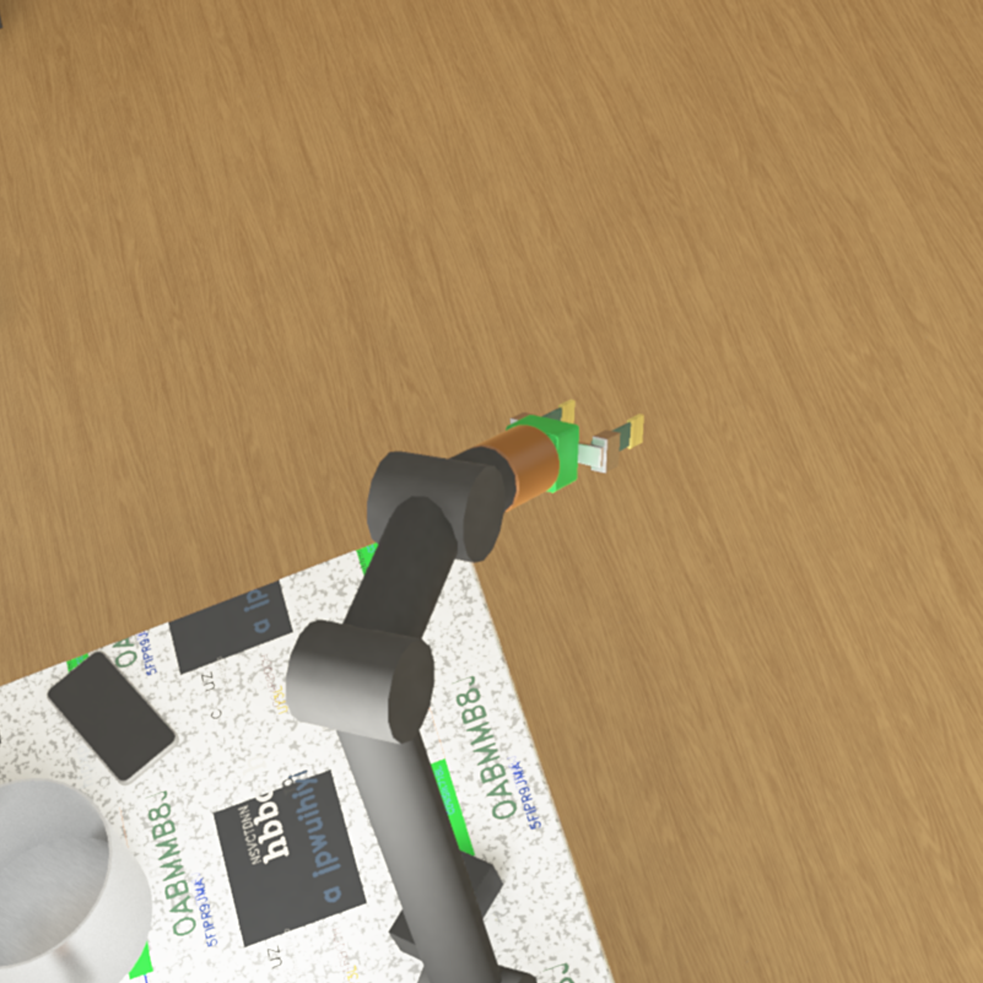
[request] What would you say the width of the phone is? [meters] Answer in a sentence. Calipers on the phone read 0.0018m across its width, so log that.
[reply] 0.0018m can't be right. It looks like about 0.07m.
